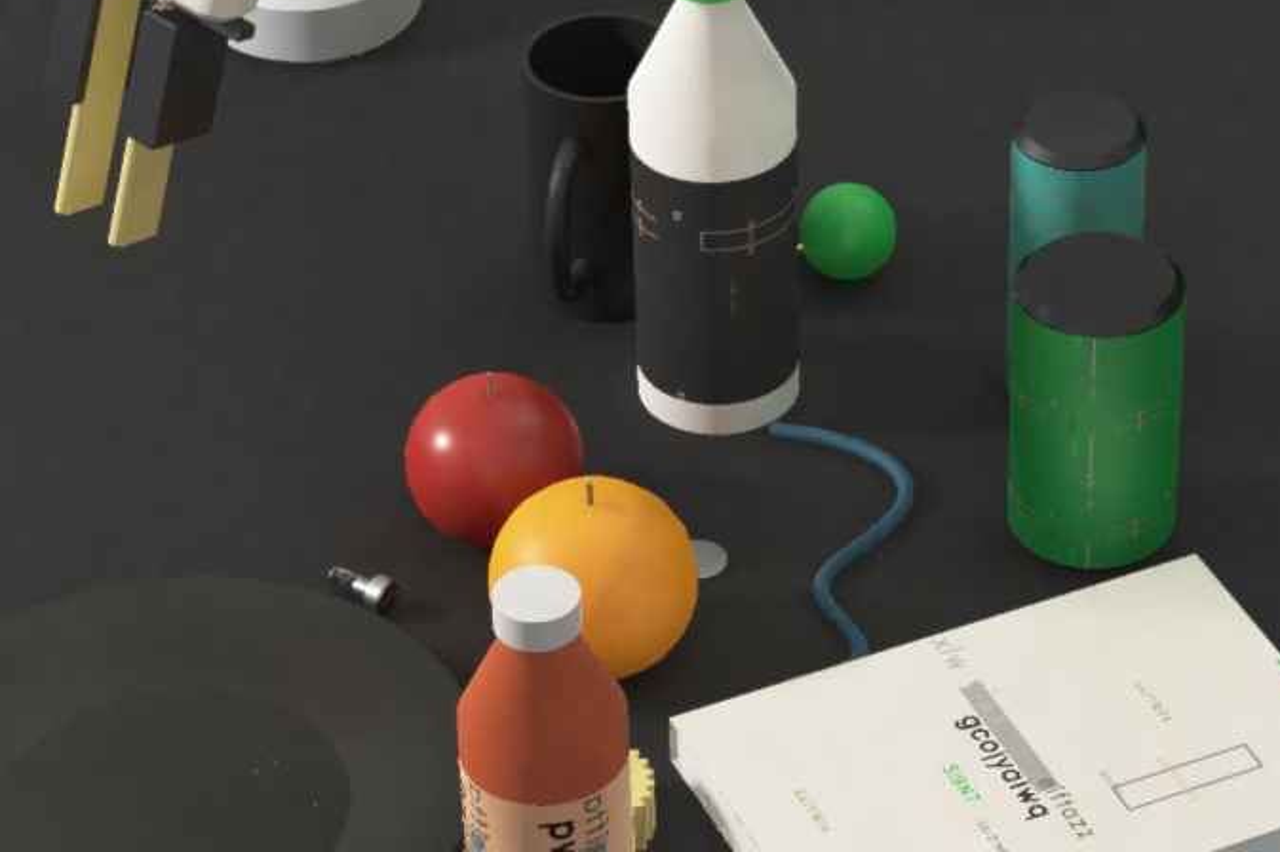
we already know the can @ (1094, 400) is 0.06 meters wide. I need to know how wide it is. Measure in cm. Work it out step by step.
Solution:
Physical span: about 6.0 cm (as stated)
There's nothing to calculate: the width is 6.0 cm.
